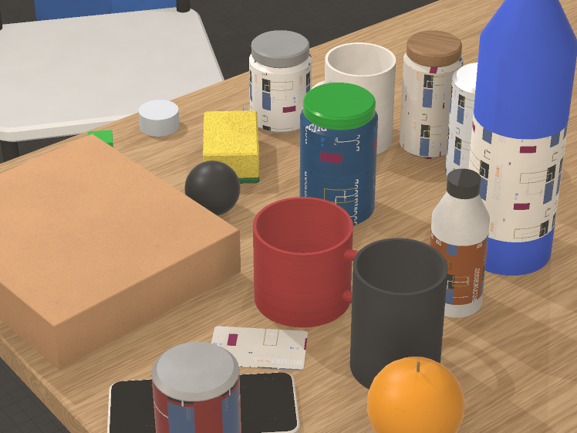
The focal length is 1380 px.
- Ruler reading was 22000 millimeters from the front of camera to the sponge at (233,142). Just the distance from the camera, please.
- It looks closer to 1464 millimeters, so I'd double-check that 22000 millimeters.
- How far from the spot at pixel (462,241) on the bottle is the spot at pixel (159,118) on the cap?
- Roughly 445 millimeters.
